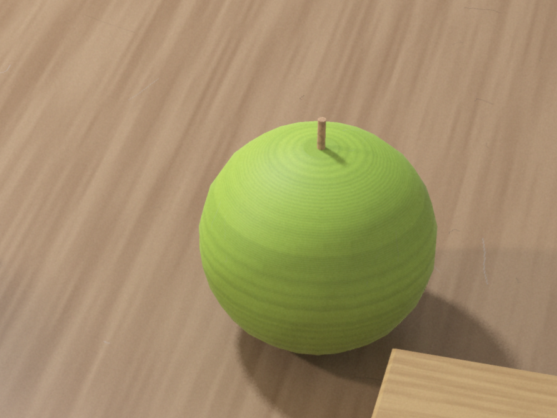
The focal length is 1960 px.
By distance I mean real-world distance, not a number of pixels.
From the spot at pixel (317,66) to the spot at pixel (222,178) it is 16 cm.
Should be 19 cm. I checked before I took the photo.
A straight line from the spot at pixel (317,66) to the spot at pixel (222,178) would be 19 cm long.
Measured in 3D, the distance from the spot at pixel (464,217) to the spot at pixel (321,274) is 13 cm.
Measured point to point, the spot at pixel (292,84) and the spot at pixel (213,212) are 18 cm apart.
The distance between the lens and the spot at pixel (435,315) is 73 cm.
